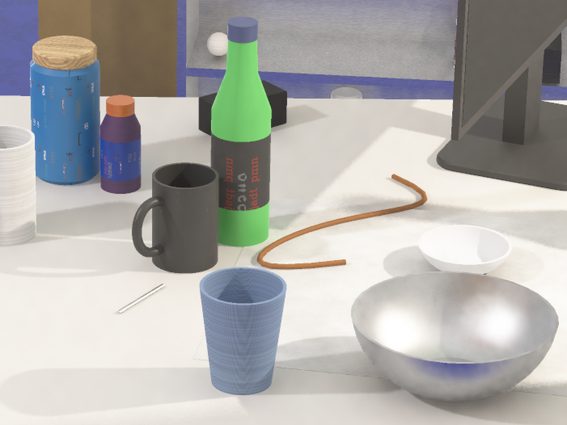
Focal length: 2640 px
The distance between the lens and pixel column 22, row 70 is 16.3 ft.
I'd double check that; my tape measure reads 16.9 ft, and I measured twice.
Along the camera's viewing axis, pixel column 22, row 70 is 16.9 ft out.
